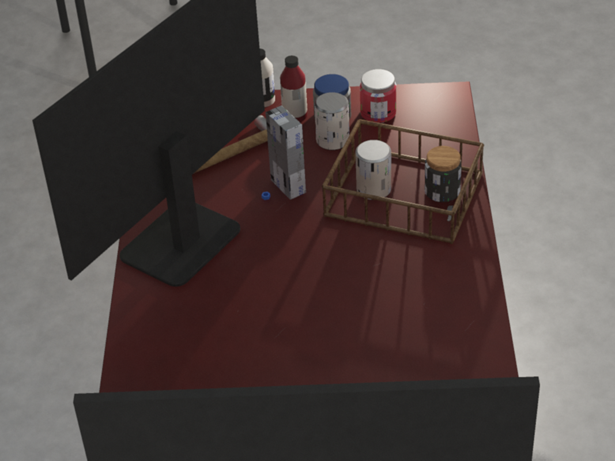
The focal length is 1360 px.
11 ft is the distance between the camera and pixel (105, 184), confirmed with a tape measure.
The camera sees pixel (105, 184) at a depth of 11 ft.
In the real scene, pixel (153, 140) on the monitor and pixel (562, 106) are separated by 8 ft, point to point.
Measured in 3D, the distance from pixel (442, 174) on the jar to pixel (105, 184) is 3 ft.
